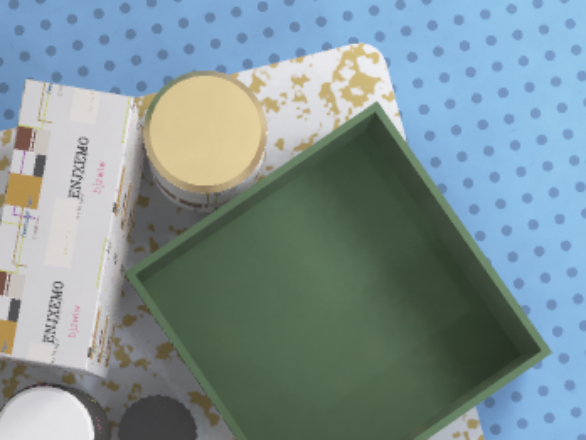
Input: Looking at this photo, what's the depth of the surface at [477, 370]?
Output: About 122.2 centimetres
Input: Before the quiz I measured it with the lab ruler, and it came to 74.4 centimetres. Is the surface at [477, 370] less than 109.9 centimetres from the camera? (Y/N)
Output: Y
